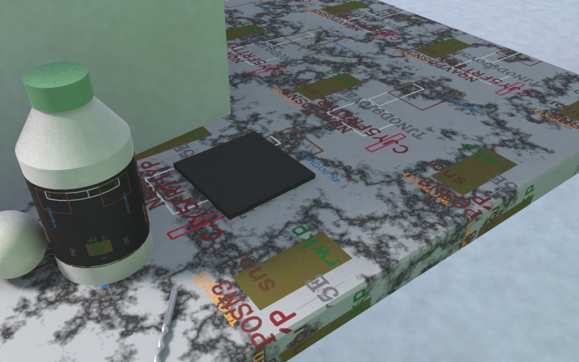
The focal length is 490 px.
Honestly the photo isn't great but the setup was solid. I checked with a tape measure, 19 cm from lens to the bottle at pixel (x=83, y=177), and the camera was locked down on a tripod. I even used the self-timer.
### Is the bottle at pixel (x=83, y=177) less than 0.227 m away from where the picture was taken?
Yep.

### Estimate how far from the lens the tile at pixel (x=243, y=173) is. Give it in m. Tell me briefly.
0.289 m.

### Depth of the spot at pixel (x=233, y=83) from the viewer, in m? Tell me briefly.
Depth: 0.392 m.

